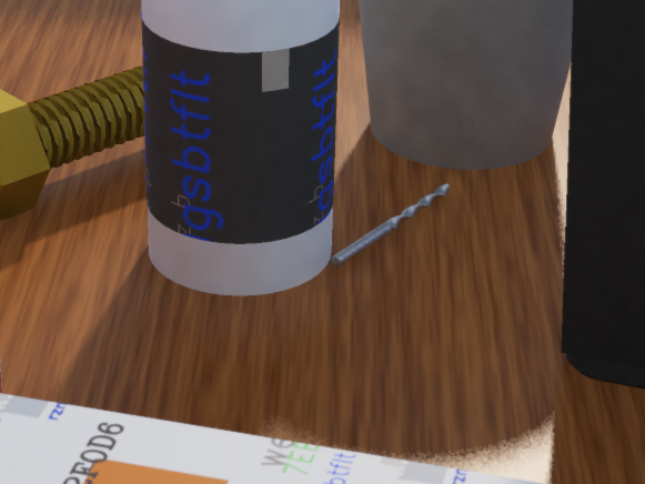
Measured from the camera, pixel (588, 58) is 13in away.
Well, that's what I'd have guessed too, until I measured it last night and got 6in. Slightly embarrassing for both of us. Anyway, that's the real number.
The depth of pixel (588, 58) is 6in.
